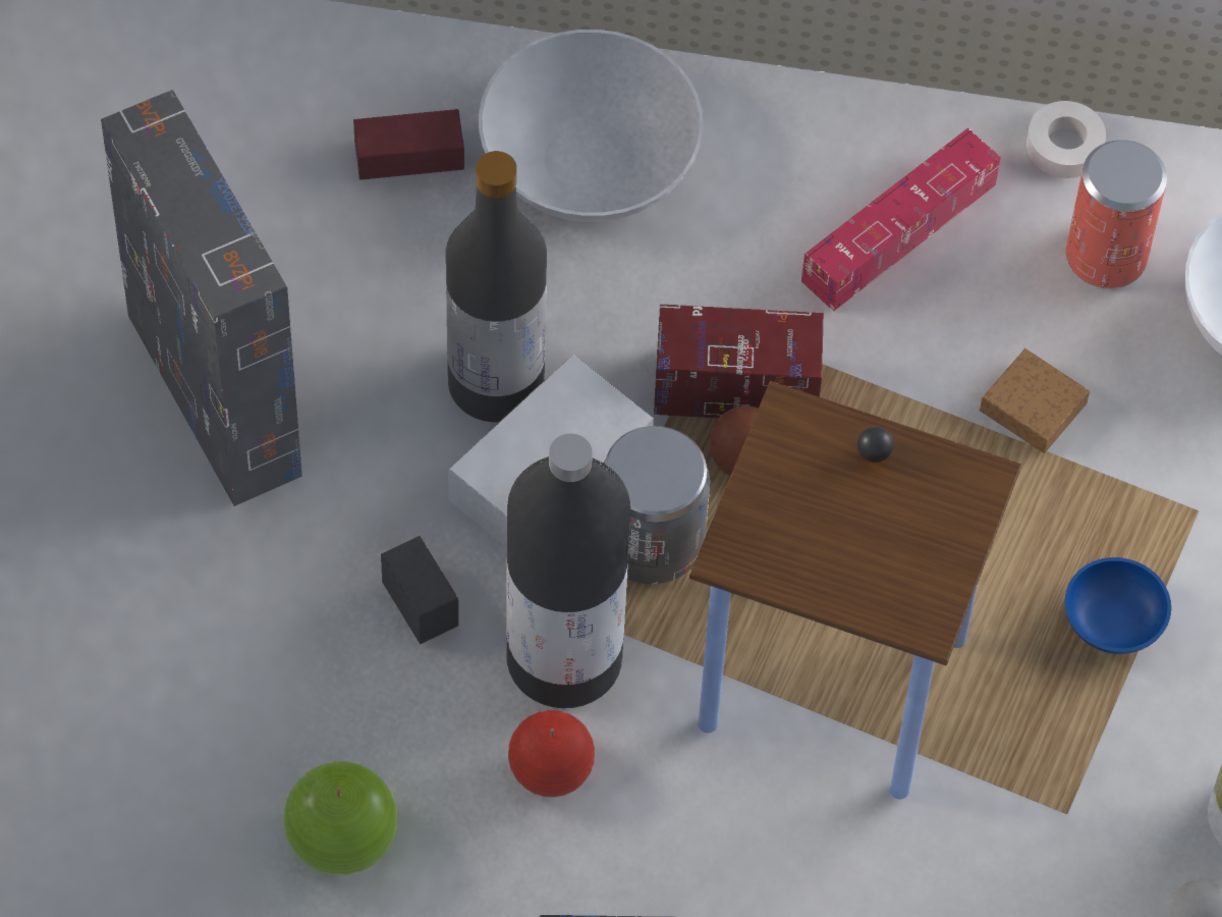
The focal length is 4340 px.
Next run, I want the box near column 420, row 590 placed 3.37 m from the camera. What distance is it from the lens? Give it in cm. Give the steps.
Actual size ≈ 4.4 cm
Opposite edges: (396, 604), (443, 575)
Size in the image = √((443 − 396)² + (604 − 575)²) = 55 px
Depth = focal length × actual size ÷ size in the image = 4340 × 4.4 ÷ 55 = 347.2 cm
